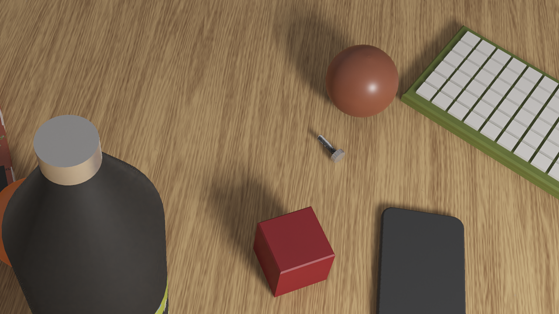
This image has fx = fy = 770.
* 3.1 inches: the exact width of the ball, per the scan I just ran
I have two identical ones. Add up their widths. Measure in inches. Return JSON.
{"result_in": 6.2}

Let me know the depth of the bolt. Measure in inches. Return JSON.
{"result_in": 32.5}

